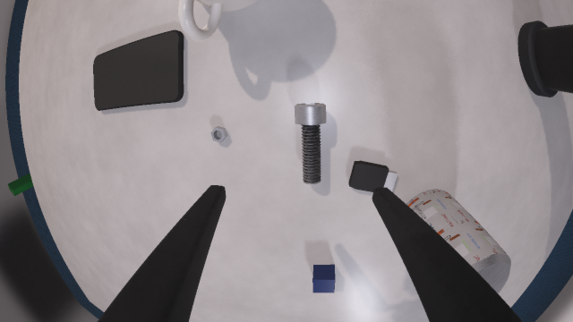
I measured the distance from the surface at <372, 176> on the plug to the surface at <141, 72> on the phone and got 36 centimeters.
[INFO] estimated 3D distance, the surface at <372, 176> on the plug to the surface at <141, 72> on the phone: 36 centimeters
